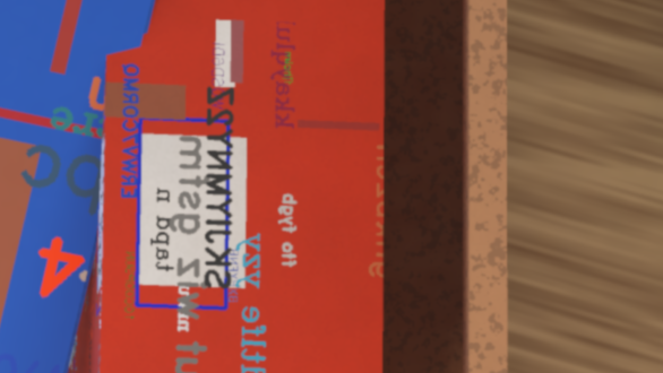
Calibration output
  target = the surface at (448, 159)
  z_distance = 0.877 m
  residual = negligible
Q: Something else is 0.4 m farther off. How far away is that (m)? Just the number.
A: 1.277
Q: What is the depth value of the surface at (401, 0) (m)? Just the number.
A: 0.885
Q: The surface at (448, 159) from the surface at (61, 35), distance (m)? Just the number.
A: 0.153
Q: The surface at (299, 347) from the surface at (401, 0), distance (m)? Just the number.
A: 0.162
